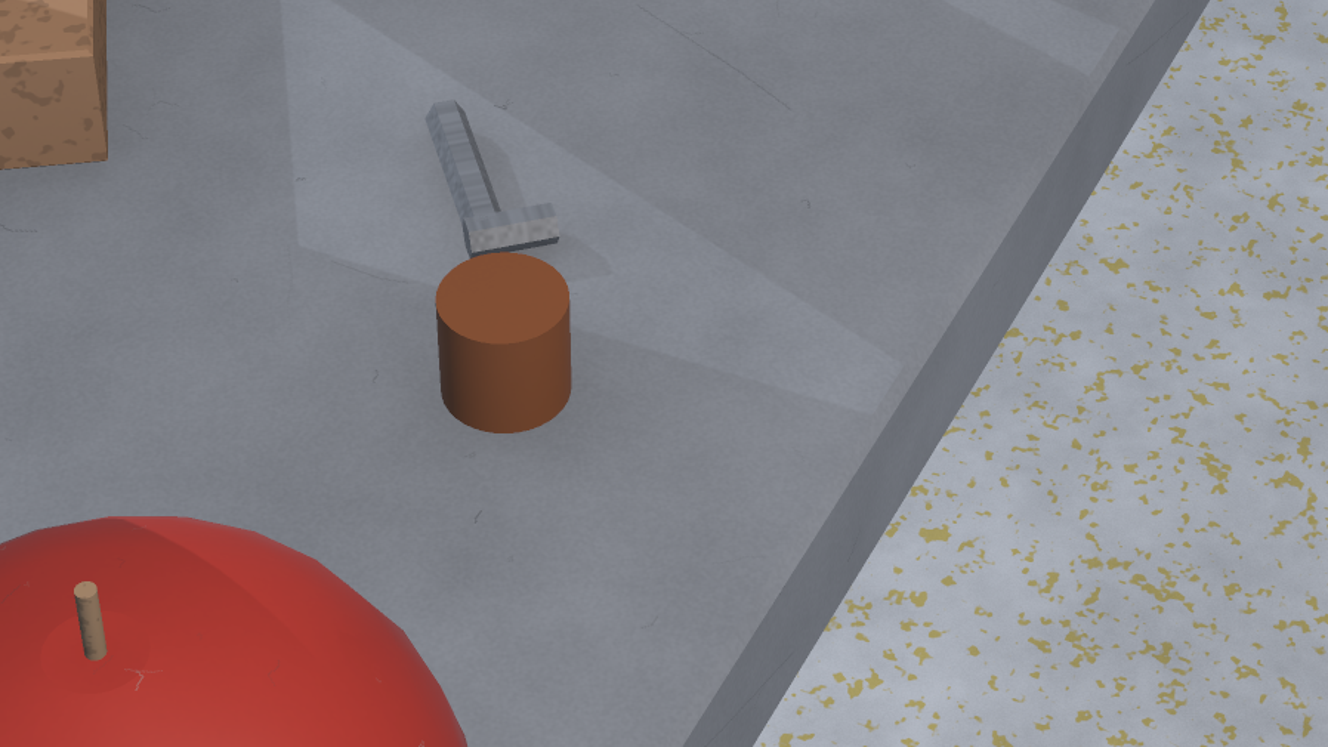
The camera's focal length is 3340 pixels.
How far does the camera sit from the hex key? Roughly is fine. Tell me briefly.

Roughly 54 cm from the viewpoint.

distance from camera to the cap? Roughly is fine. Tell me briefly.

Roughly 49 cm.

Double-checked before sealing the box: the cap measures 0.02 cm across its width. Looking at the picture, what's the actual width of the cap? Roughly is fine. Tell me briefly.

Roughly 2 cm. The 0.02 cm figure must have the wrong number or unit.

